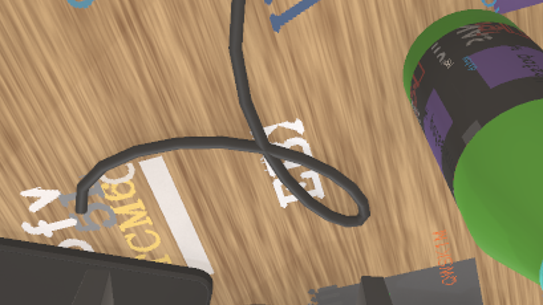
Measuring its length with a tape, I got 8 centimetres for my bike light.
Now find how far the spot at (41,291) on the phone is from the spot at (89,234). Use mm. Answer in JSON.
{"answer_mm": 38}
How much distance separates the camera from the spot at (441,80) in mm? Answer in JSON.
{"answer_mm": 204}
